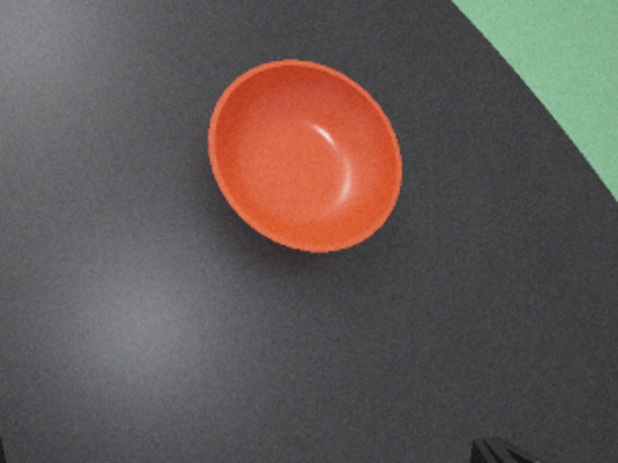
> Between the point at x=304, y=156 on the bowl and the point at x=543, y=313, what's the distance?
18.2 cm
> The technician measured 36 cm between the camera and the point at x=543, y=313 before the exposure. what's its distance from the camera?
36 cm
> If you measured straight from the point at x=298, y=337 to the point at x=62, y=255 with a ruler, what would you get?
12.3 cm
